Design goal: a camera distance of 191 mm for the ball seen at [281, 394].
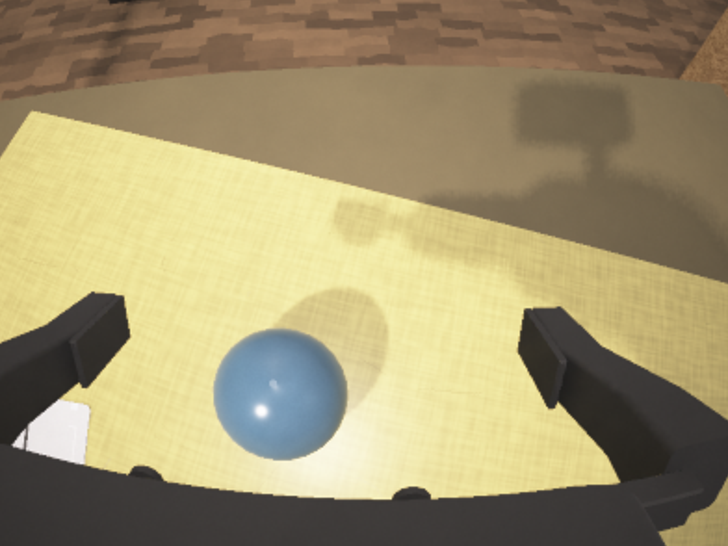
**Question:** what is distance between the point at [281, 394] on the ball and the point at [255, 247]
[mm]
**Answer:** 104 mm

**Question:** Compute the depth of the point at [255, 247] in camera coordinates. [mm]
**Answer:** 257 mm

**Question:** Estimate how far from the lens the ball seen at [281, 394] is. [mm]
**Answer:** 175 mm

